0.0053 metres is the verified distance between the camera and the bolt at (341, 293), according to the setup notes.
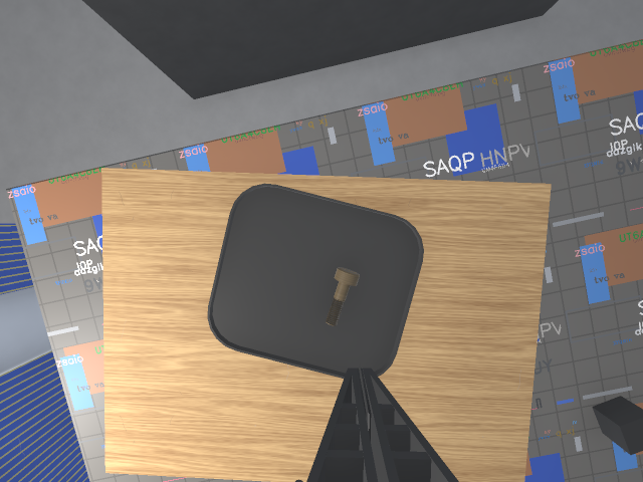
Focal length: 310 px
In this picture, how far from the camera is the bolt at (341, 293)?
It looks closer to 0.297 metres, so I'd double-check that 0.0053 metres.
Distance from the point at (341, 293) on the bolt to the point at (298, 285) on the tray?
0.045 metres
